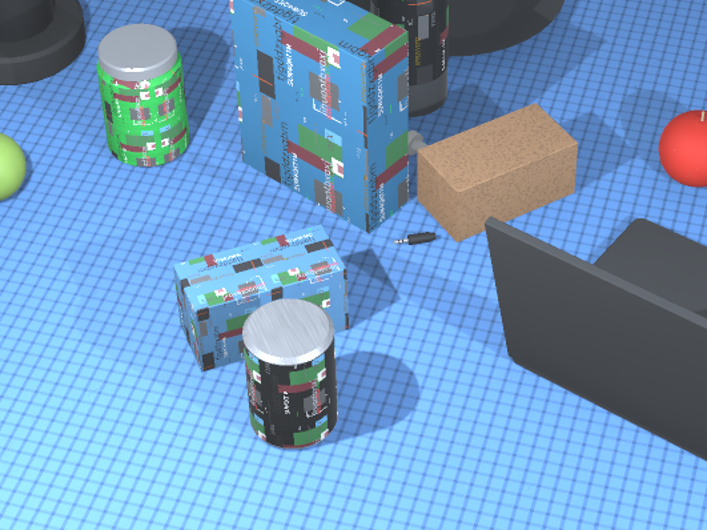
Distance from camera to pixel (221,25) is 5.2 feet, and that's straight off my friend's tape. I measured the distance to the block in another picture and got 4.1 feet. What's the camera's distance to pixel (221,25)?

5.2 feet

